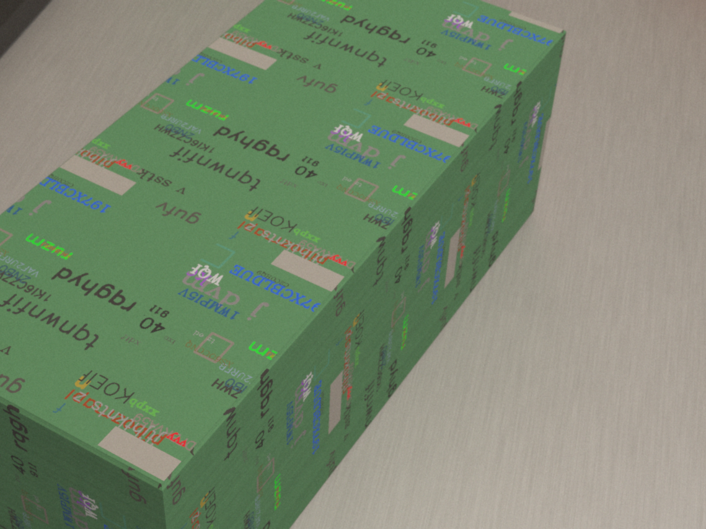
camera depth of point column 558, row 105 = 0.451 metres
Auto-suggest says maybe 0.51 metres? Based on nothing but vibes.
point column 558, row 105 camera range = 0.451 metres
